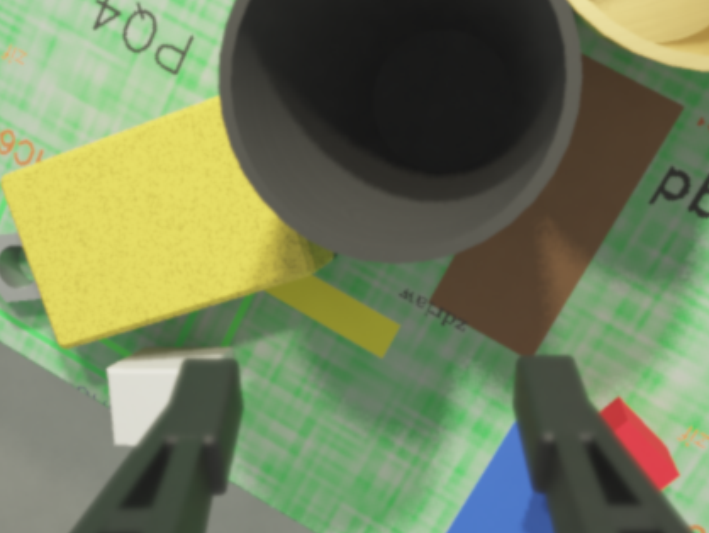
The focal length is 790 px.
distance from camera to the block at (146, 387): 27.7 centimeters
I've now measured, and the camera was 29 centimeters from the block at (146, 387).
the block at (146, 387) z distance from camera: 29 centimeters
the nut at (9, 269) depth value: 32.2 centimeters
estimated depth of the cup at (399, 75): 28.1 centimeters
